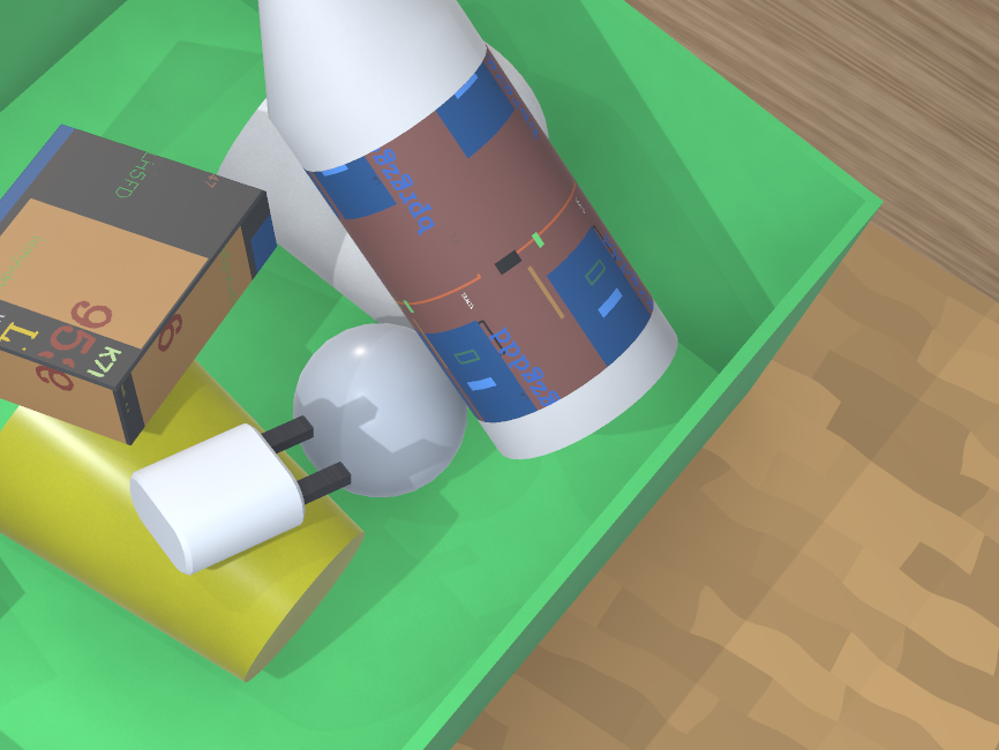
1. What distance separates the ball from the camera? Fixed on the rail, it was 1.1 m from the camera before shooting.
1.1 m, going by the figure you gave.
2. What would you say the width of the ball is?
0.051 m
